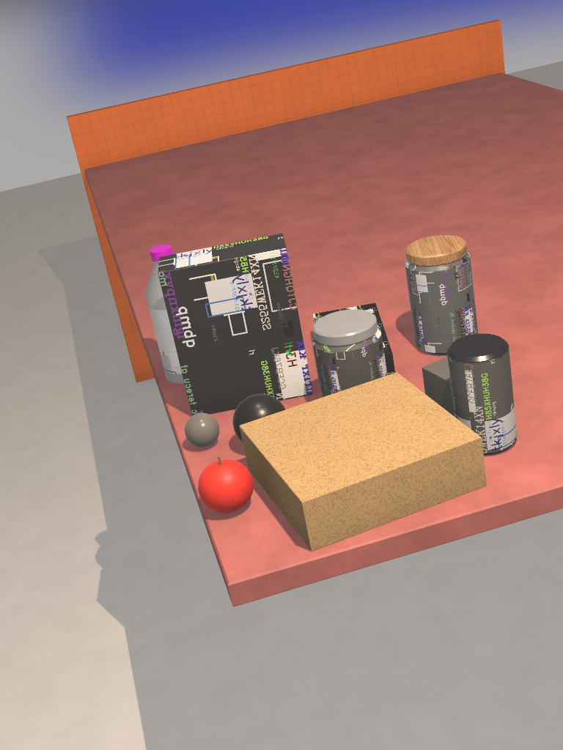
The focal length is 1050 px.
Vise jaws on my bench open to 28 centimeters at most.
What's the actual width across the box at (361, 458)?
Around 22.2 centimeters
